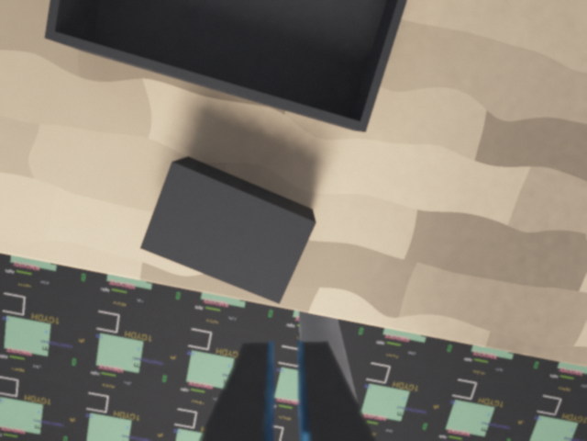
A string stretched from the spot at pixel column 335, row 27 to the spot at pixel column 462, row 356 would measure 120cm.
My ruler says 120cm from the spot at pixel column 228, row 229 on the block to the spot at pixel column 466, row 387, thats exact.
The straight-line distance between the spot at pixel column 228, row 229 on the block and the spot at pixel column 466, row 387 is 120cm.
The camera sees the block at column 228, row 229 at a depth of 26cm.
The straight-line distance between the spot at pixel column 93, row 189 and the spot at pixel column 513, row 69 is 29cm.
